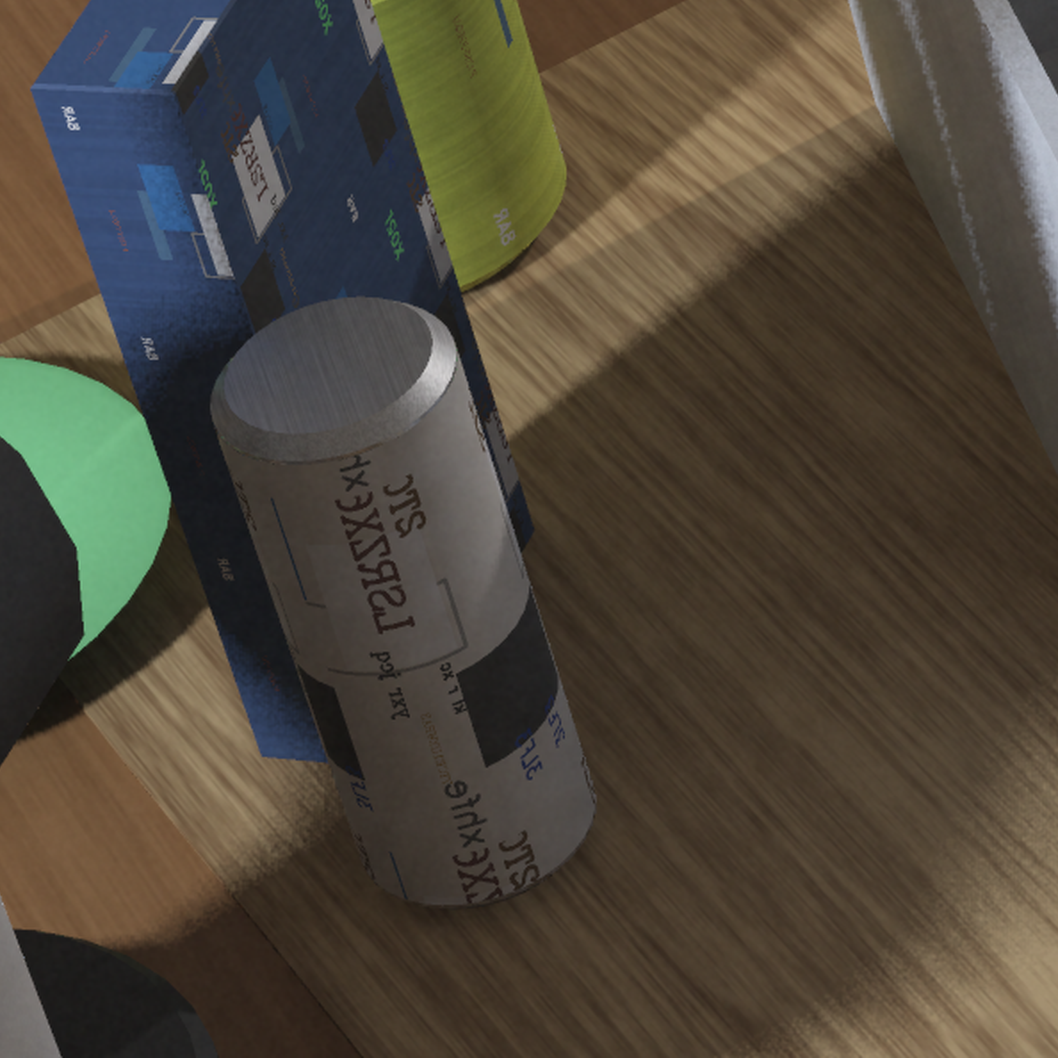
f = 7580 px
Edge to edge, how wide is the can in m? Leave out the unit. 0.05
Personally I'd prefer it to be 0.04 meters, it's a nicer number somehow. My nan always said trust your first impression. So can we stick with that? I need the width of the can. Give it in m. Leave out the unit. 0.05
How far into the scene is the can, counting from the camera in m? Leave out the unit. 1.58
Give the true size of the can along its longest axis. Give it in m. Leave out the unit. 0.14
